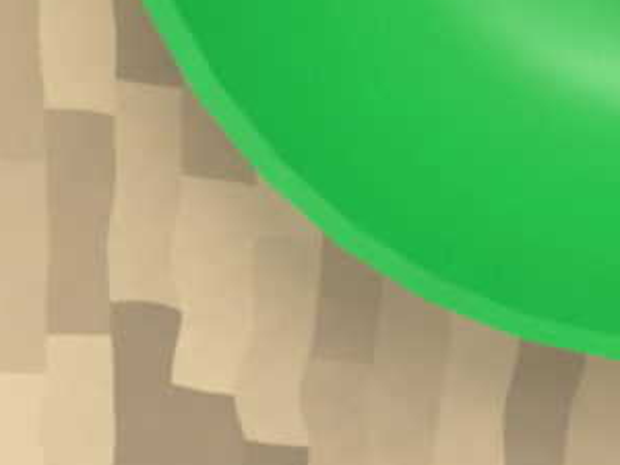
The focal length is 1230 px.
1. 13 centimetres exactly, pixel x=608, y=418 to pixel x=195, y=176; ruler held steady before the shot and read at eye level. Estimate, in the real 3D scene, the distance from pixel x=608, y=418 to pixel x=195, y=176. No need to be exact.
No need to estimate: it's 13 centimetres.
